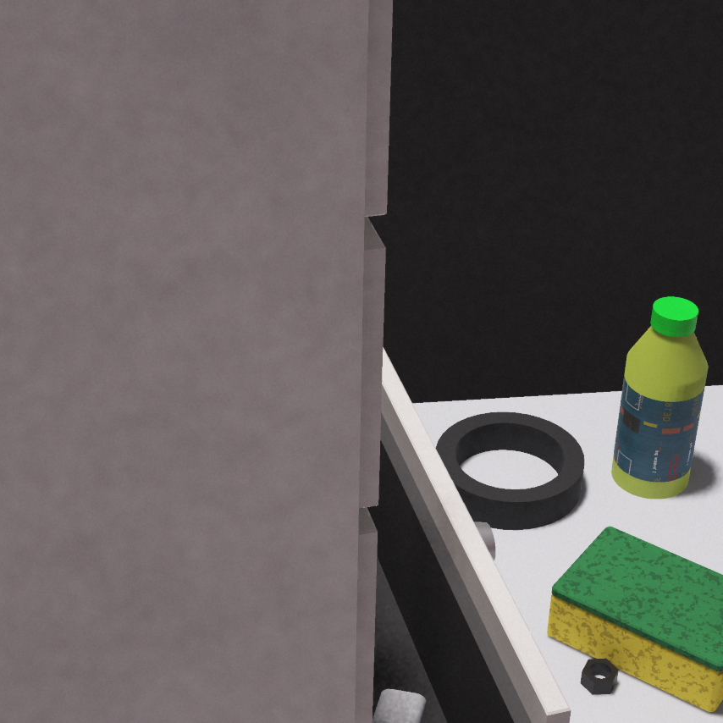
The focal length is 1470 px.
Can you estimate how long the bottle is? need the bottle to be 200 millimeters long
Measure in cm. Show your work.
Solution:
Distance from the camera ≈ 99.9 cm
Opposite edges: (647, 498), (676, 297)
Span in the image = sqrt((676 - 647)^2 + (498 - 297)^2) = 203 px
Real span = distance from the camera * span in the image / focal length = 99.9 * 203 / 1470 = 13.8 cm
